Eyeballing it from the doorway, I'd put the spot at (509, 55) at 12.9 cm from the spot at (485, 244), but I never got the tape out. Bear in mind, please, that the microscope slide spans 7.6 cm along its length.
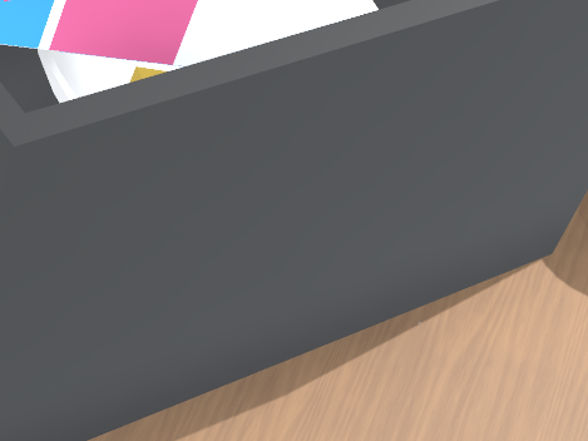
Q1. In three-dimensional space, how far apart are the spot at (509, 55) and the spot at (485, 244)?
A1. 12.1 cm.

